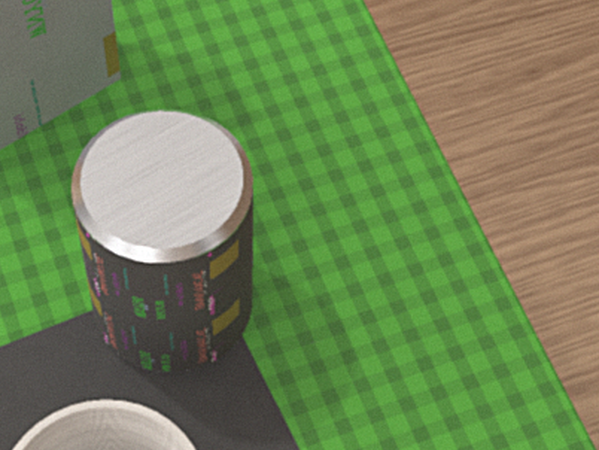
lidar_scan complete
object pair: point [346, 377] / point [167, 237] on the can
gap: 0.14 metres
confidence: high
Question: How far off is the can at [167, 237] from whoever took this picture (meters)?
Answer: 0.641 metres

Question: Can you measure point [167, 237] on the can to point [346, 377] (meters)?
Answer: 0.14 metres

